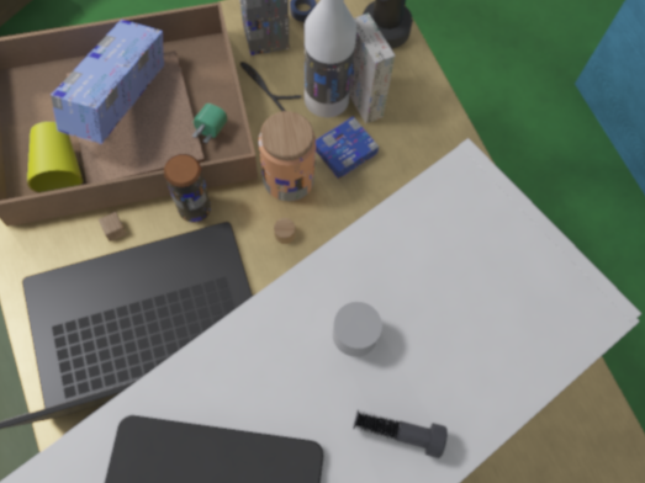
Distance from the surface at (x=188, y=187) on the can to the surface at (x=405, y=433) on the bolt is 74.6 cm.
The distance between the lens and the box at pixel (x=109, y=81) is 133.5 cm.
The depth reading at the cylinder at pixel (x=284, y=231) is 138.3 cm.
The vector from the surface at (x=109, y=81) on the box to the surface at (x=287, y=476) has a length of 92.3 cm.
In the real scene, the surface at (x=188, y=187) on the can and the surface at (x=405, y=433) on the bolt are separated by 74.6 cm, point to point.
